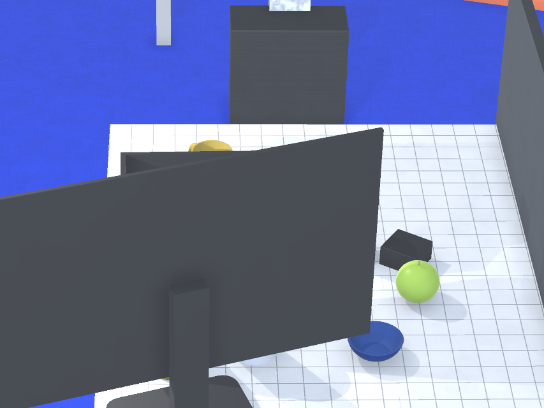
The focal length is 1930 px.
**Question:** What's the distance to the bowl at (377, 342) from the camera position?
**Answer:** Around 10.5 ft.

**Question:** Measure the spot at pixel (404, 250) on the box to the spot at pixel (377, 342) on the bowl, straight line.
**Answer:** The distance is about 0.7 ft.

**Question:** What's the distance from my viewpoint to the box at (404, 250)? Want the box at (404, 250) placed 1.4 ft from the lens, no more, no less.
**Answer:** Maybe 11 ft.

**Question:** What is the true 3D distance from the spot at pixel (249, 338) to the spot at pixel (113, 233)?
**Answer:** They're about 1.1 ft apart.

